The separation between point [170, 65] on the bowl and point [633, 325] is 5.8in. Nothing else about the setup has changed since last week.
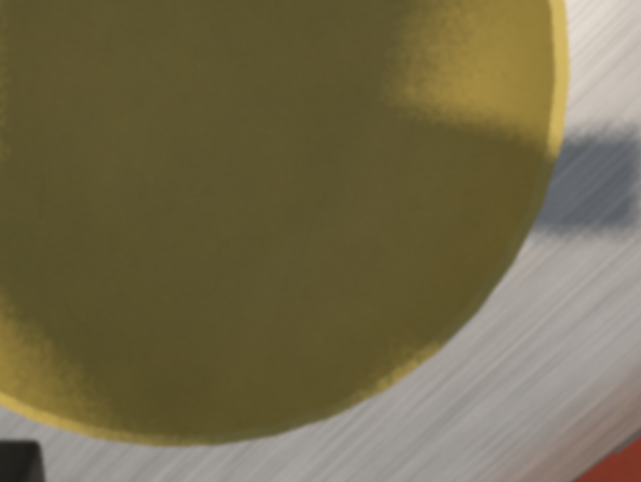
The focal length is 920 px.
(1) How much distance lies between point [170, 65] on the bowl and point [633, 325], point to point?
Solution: 5.8in.
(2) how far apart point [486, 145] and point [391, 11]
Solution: 1.5in.
